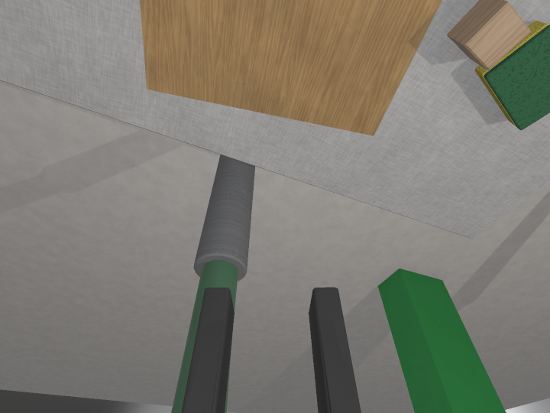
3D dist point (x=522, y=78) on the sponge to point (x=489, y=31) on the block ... 74 mm
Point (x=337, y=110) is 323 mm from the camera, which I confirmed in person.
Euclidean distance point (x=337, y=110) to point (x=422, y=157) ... 131 mm
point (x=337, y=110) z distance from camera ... 323 mm
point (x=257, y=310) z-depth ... 1957 mm
